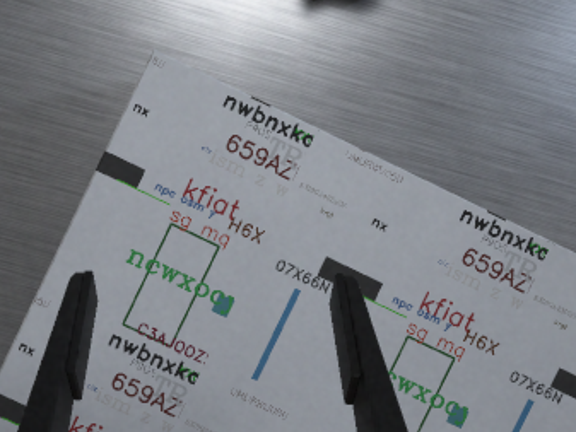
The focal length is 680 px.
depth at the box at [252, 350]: 25.7 cm
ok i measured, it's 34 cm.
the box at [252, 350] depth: 34 cm
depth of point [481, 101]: 47.3 cm
